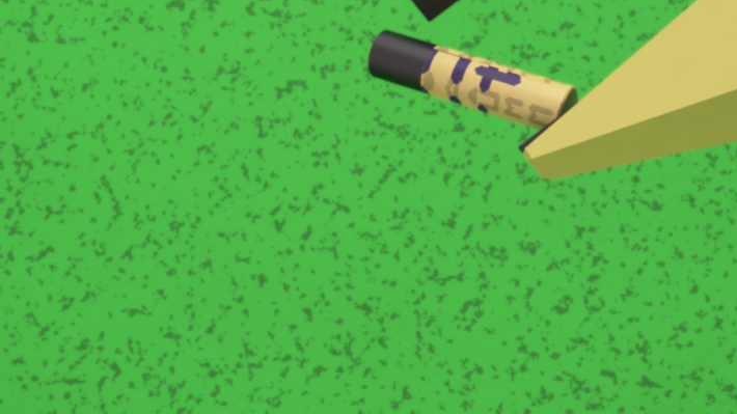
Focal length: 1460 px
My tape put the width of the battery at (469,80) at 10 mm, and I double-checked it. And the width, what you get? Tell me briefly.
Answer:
Based on your figure, 10 mm.
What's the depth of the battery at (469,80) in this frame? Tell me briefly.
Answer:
It's 292 mm away.
